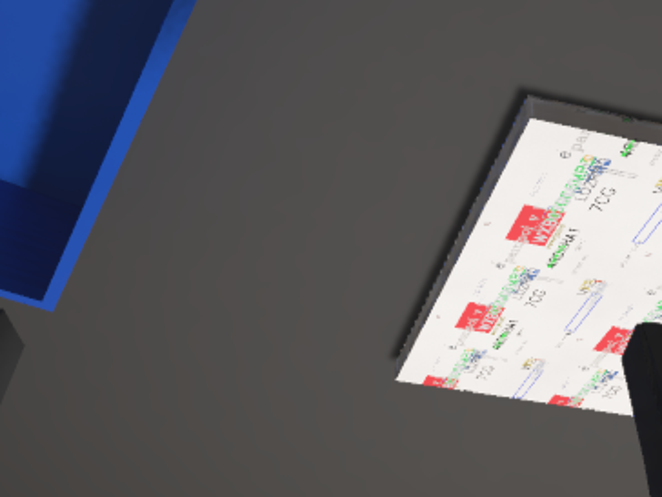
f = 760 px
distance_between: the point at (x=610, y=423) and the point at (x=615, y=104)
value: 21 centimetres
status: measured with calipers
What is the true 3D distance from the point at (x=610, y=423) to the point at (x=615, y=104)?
21 centimetres
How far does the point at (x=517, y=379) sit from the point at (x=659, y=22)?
17.7 centimetres
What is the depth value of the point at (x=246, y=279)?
30 centimetres
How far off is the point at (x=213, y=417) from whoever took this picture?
39.9 centimetres
